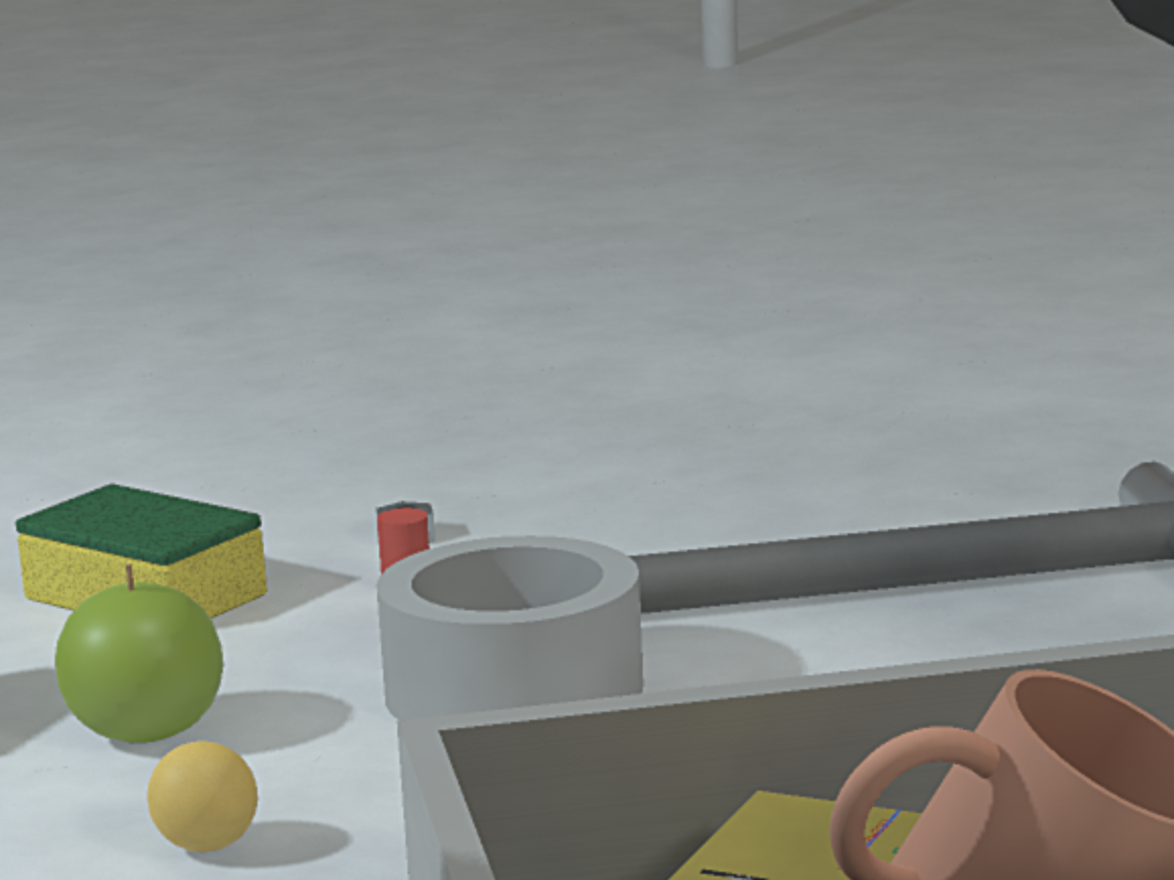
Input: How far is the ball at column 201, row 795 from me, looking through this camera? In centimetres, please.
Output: approximately 108.2 centimeters
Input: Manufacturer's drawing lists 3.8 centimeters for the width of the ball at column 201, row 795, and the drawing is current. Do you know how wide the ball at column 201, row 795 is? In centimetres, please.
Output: 3.8 centimeters
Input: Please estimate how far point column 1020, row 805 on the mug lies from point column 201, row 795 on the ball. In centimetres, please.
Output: approximately 33.1 centimeters
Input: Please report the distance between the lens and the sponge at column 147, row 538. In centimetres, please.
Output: approximately 132.2 centimeters
